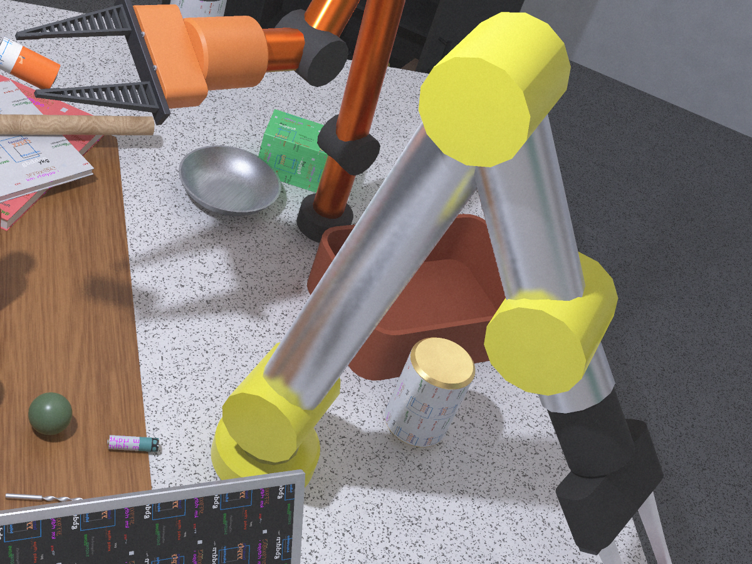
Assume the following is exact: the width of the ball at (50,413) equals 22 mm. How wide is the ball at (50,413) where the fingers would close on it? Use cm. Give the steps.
True size ≈ 2.2 cm, as given
So the width is 2.2 cm.
